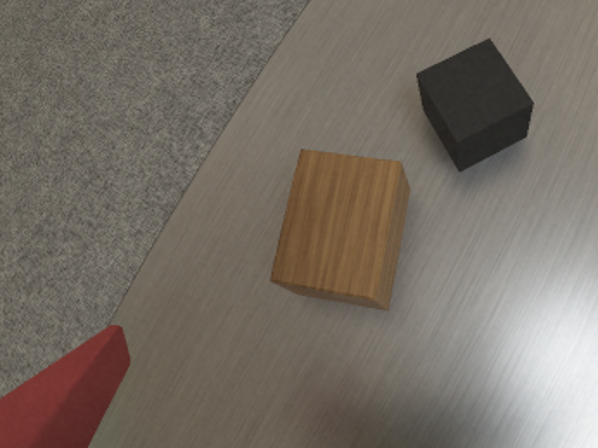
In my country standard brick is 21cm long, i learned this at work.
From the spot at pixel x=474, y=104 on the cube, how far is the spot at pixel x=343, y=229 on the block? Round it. roughly 5cm
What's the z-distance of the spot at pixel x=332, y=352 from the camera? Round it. roughly 19cm
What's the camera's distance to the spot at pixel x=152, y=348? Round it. roughly 21cm
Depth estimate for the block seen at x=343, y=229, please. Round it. roughly 17cm
